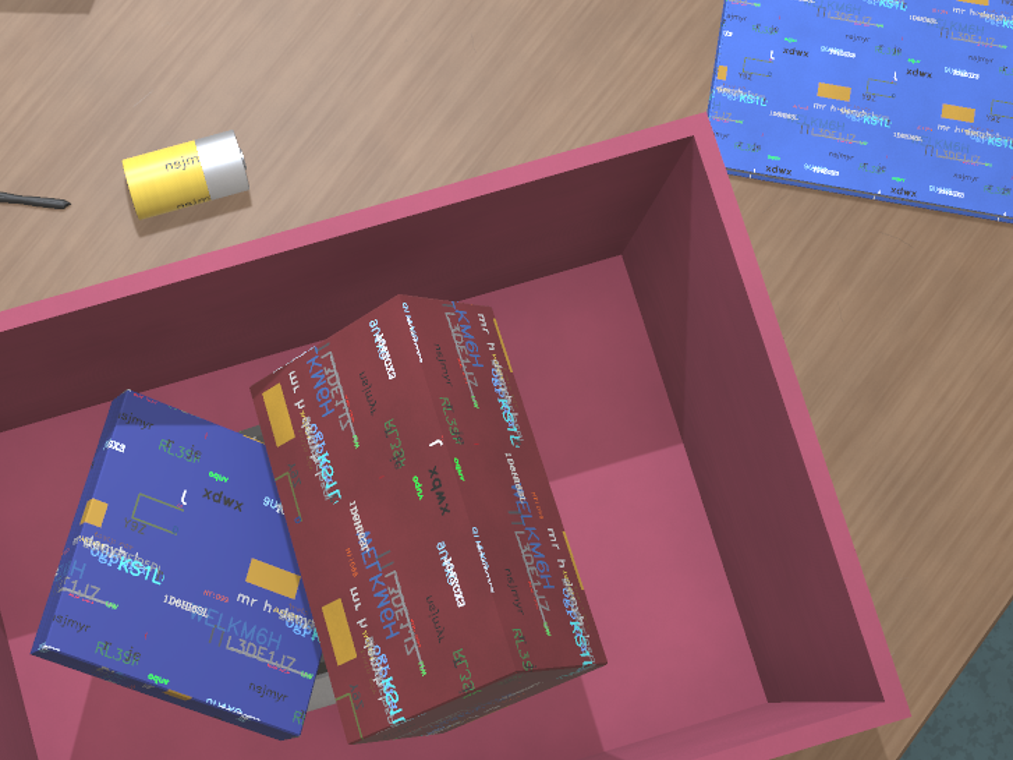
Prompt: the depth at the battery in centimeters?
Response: Its depth is about 99.3cm.

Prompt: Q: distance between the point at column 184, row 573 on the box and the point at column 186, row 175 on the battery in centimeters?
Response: Looks like 23.7cm.

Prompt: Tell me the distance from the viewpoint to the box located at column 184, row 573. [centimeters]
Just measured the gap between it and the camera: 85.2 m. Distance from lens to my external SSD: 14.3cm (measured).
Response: It looks closer to 85.2cm, so I'd double-check that 85.2 m.

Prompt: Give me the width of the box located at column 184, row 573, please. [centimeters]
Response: 11.4cm wide.

